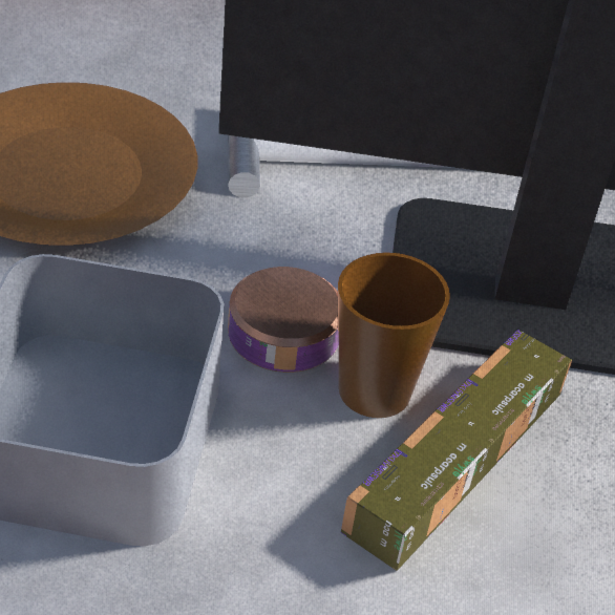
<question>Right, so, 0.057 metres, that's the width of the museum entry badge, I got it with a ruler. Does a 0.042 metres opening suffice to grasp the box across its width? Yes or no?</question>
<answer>no</answer>
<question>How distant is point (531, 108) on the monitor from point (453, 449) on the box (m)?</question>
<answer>0.25</answer>
